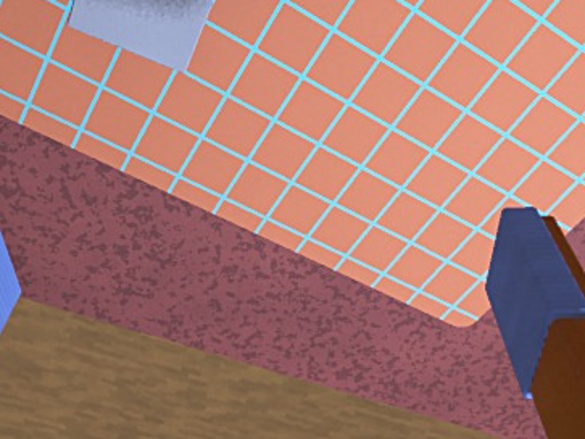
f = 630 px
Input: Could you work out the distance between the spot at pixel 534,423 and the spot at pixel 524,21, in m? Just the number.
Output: 0.269
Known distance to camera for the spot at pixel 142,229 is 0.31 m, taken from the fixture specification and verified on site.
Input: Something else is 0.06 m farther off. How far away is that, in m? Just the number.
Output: 0.37
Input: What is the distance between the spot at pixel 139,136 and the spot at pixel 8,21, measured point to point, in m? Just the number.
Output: 0.068
